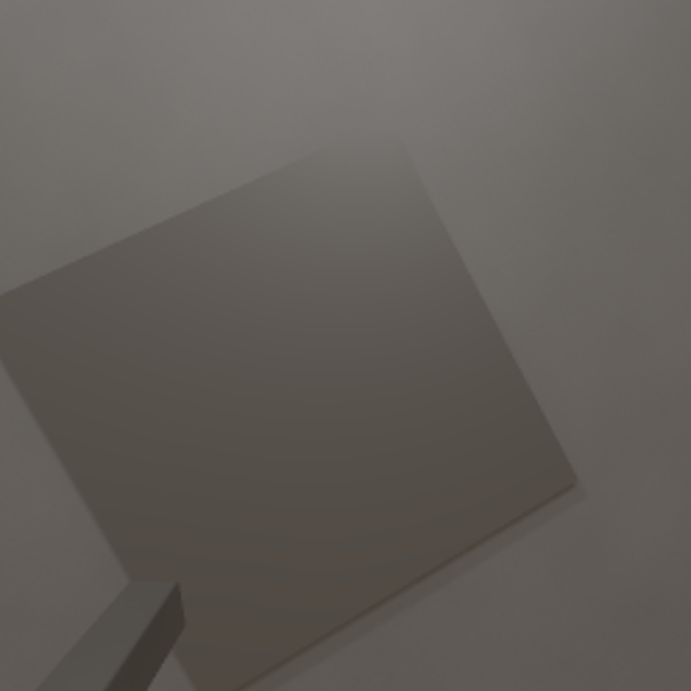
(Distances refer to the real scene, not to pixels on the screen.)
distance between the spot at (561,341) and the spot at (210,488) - 3.6 in
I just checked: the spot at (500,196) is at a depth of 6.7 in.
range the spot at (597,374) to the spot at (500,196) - 2 in
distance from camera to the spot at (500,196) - 6.7 in
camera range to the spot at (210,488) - 6.3 in
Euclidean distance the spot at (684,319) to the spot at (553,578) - 3 in
